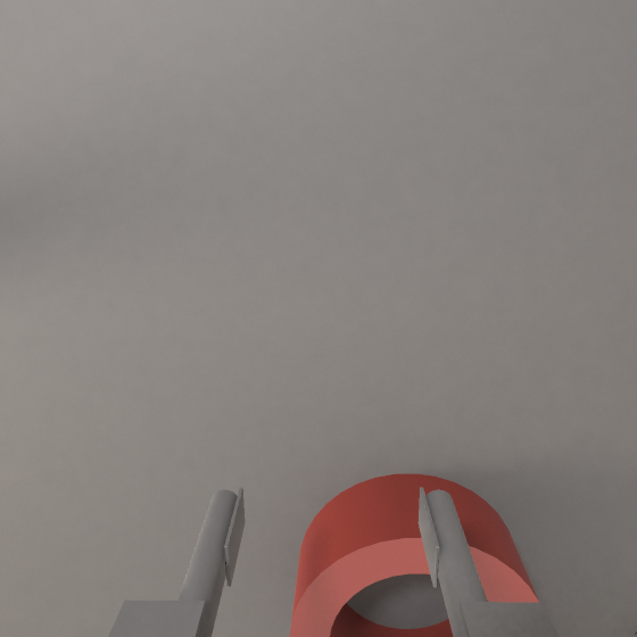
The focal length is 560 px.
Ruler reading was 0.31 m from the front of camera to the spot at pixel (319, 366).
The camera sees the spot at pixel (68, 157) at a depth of 0.29 m.
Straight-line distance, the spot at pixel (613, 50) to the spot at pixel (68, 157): 0.27 m.
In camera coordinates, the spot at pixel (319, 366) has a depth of 0.31 m.
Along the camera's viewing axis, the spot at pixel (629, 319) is 0.29 m out.
